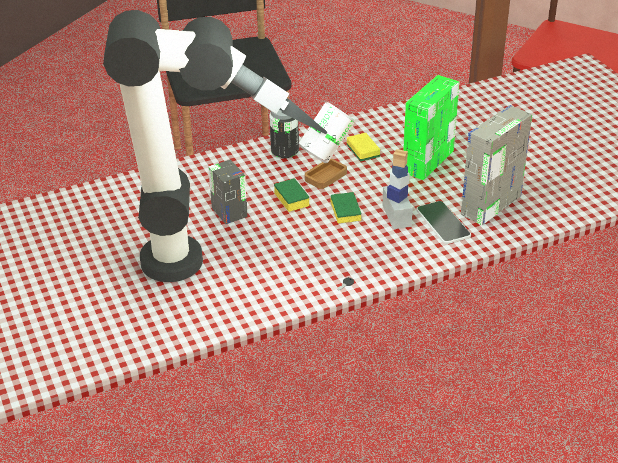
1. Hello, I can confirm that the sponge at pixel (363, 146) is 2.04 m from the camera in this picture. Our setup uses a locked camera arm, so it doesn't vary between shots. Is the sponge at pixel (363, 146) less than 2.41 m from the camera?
Yes
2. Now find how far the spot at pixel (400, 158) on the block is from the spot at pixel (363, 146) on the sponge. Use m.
0.24 m
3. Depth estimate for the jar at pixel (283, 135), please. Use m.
2.01 m
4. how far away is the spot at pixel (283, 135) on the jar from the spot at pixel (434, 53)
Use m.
1.89 m
